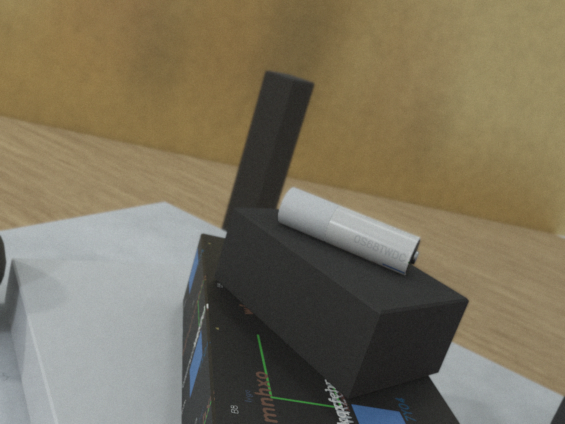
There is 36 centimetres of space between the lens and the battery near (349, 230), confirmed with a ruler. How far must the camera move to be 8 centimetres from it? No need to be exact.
28 centimetres.
